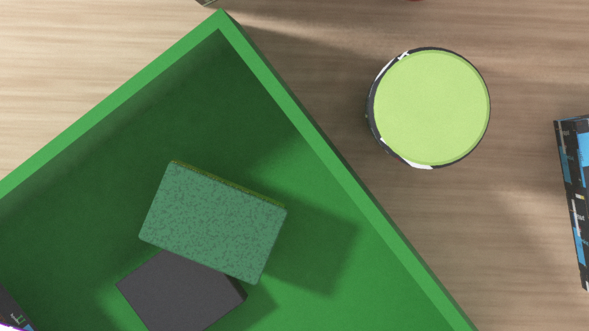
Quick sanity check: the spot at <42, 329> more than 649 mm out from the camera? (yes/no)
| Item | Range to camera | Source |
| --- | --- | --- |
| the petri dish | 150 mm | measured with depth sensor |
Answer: yes
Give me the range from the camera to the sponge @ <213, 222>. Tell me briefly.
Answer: The distance between the lens and the sponge @ <213, 222> is 729 mm.
